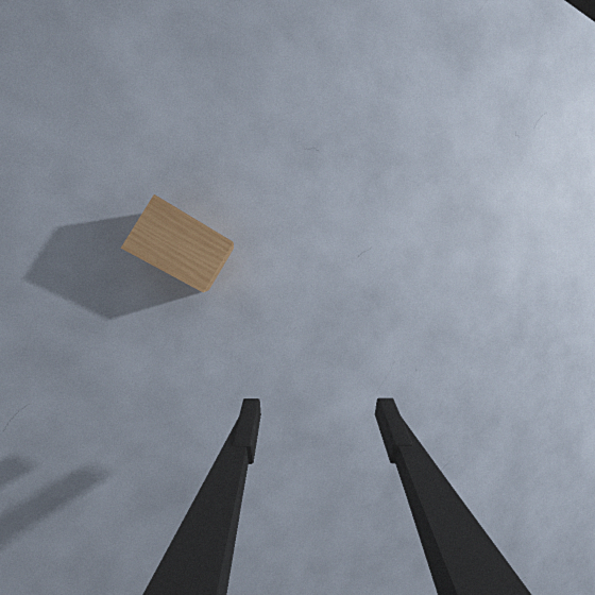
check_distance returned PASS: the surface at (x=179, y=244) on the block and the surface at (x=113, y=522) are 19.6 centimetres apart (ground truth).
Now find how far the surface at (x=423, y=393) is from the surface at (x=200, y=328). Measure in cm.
It comes to 19.3 centimetres.
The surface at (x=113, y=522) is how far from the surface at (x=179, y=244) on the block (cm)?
Straight line: 19.6 centimetres.
